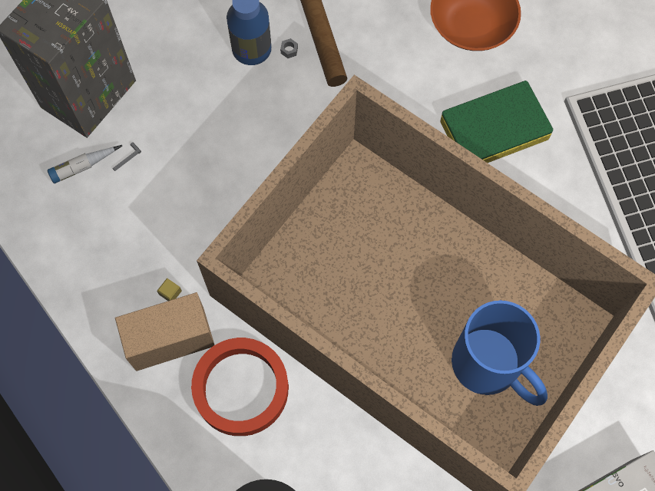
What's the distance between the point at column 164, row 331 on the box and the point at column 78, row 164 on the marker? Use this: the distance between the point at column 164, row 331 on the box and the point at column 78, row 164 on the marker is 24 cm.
24 cm
